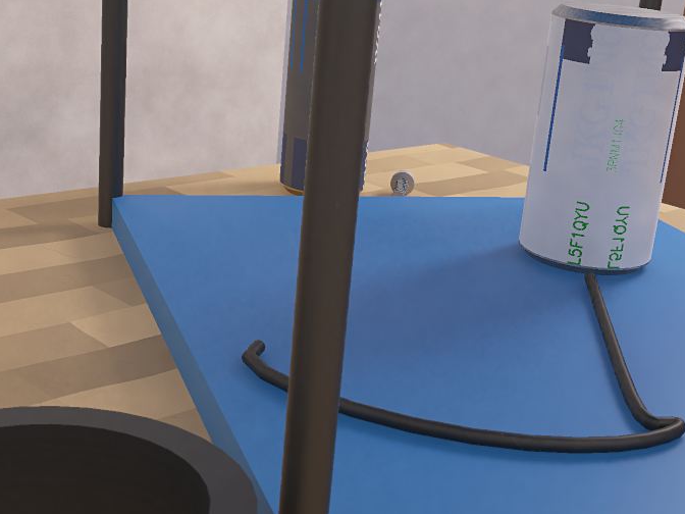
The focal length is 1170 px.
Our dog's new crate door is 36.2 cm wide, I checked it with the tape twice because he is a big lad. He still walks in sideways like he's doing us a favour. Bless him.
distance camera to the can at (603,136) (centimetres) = 54
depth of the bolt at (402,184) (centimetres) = 72.8
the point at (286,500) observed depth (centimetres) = 28.8
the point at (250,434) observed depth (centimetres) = 36.7
